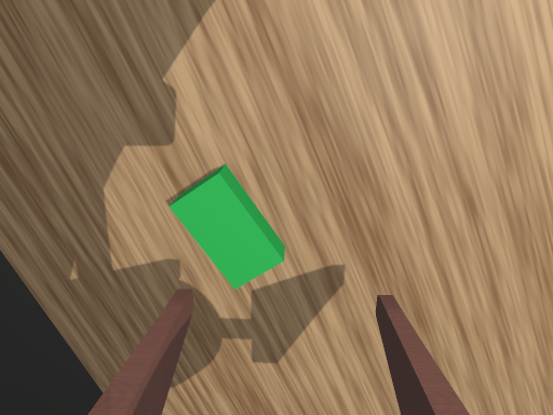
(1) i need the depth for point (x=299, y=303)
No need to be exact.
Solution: About 23 centimeters.
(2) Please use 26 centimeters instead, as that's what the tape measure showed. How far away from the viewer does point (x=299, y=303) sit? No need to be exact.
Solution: 26 centimeters.
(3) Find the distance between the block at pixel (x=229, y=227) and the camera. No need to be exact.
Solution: About 22 centimeters.
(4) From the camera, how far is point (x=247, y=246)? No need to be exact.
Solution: About 23 centimeters.
